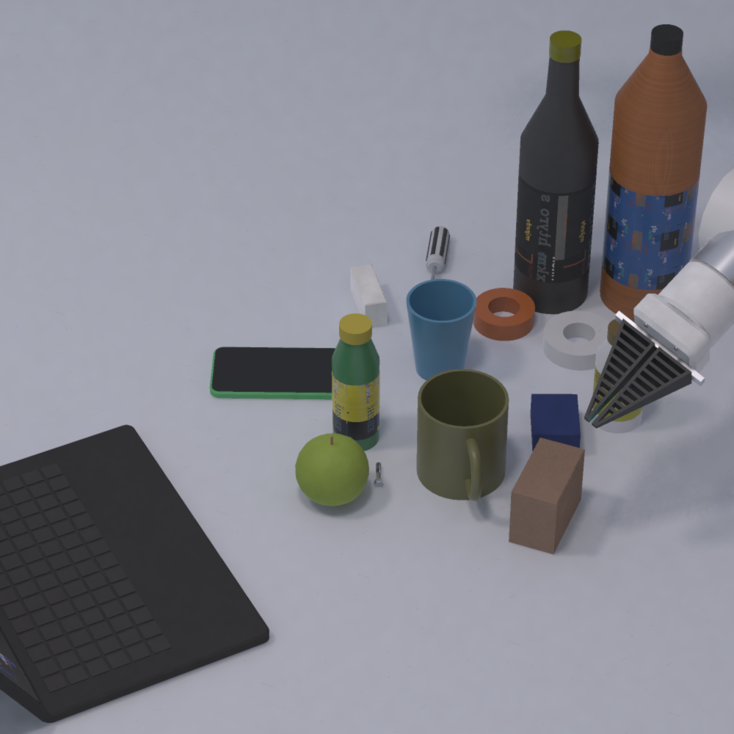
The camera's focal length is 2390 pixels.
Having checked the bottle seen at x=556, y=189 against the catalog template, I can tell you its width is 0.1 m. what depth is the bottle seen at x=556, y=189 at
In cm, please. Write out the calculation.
Real size = 10.0 cm, as given
Endpoints: (519, 169), (596, 174)
Size in the image = √((596 - 519)² + (174 - 169)²) = 77 px
Depth = focal length · real size / size in the image = 2390 · 10.0 / 77 = 310.4 cm
